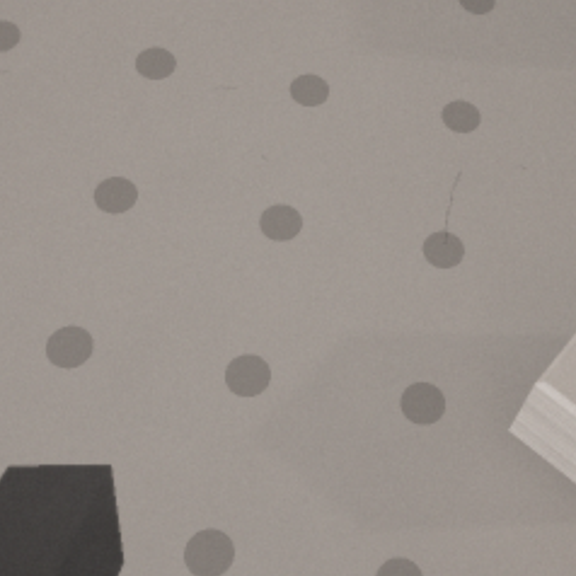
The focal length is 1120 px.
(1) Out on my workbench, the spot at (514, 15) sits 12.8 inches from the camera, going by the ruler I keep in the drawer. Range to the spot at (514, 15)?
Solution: 12.8 inches.
